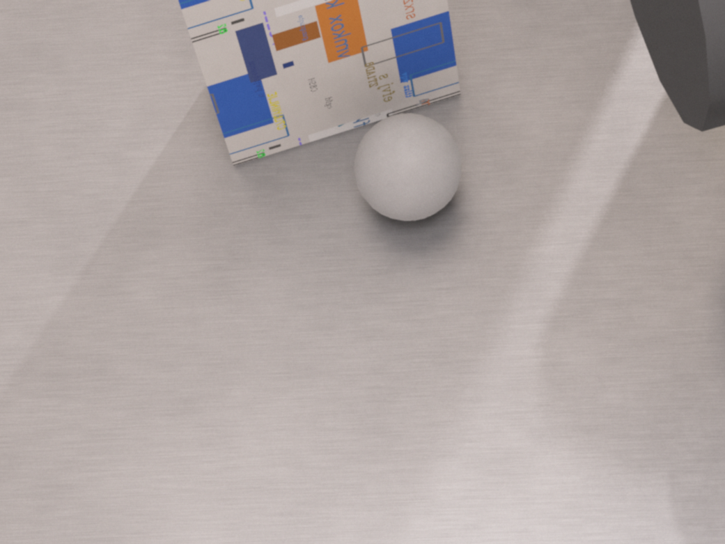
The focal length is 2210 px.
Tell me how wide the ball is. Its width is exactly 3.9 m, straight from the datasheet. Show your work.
3.9 m can't be right, so I'll go by the picture.
Distance ≈ 80.9 cm
Endpoints: (354, 167), (461, 167)
Size in the image = 461 - 354 = 107 px
Real size = distance × size in the image / focal length = 80.9 × 107 / 2210 = 3.9 cm
